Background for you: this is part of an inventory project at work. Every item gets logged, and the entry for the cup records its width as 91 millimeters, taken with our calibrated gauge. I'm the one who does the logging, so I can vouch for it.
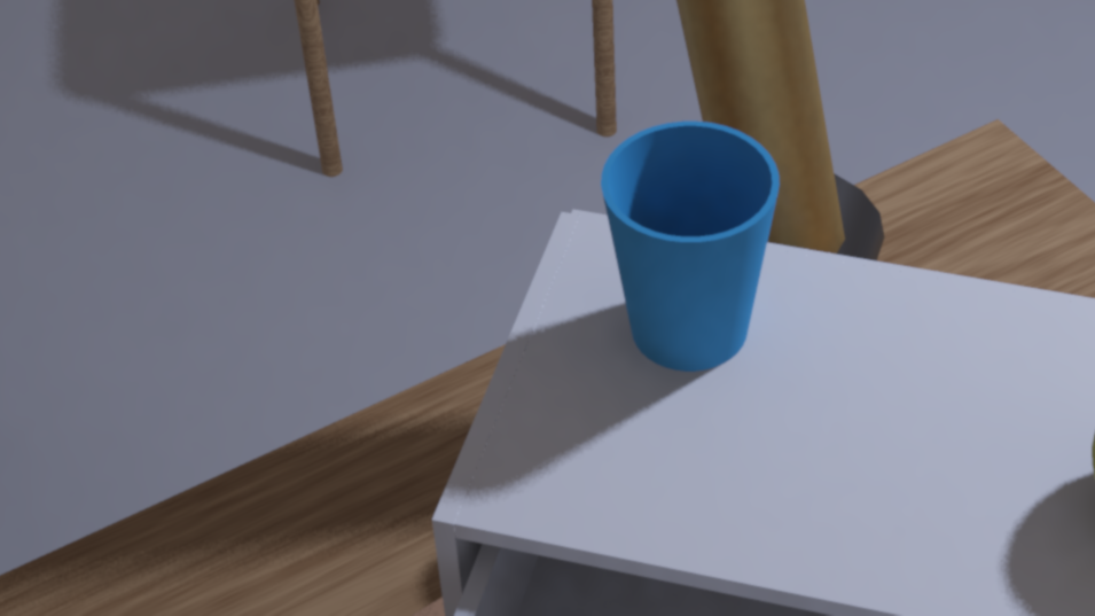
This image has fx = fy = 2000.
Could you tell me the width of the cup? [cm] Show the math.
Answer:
Actual span = 9.1 cm (given)
Answer: 9.1 cm
